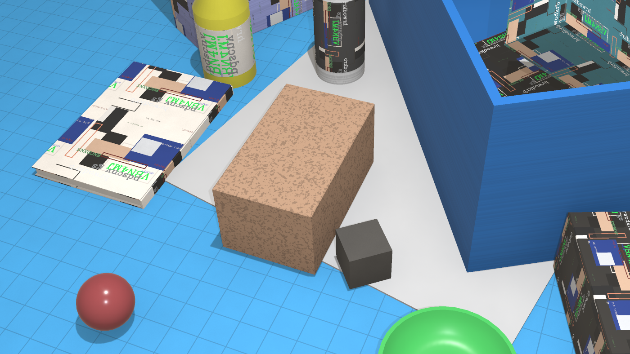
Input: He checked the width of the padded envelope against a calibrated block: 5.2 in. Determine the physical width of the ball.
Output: My estimate is 1.6 in.
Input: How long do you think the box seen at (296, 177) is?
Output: Looks like 6 in.
